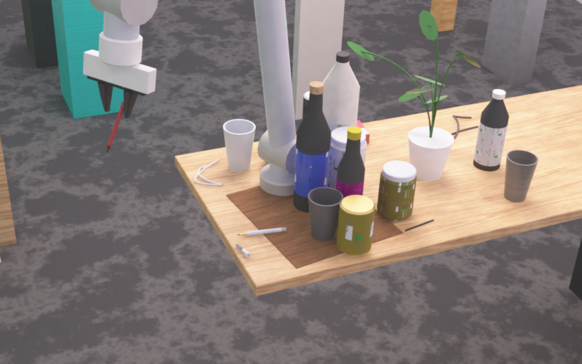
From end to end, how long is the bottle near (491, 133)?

0.21 metres

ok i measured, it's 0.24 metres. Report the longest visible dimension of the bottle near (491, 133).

0.24 metres

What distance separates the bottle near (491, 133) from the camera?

2.48 metres

